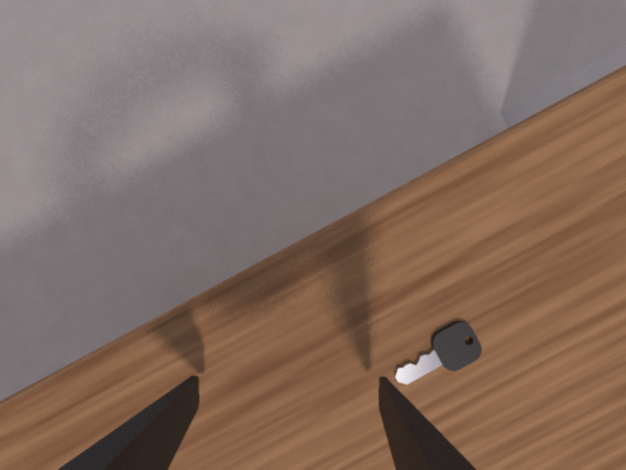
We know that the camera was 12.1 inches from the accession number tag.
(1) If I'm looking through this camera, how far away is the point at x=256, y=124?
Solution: Approximately 38.7 inches.
